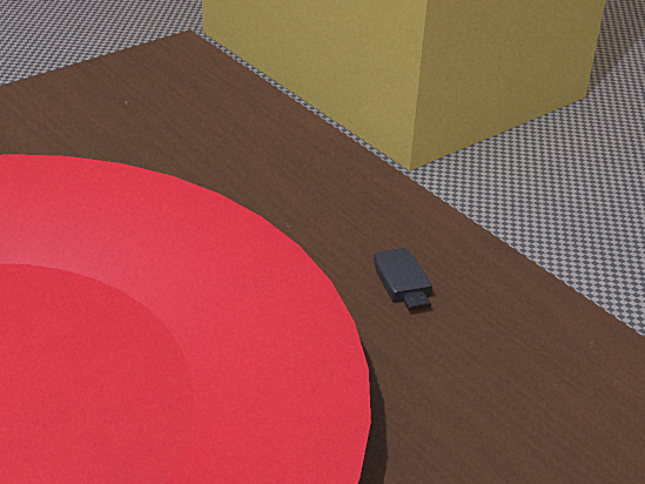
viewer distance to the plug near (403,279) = 37.7 centimetres
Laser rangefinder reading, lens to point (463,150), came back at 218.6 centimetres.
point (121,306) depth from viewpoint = 36.1 centimetres
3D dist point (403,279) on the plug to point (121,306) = 9.6 centimetres
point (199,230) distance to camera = 38.1 centimetres
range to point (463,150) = 218.6 centimetres
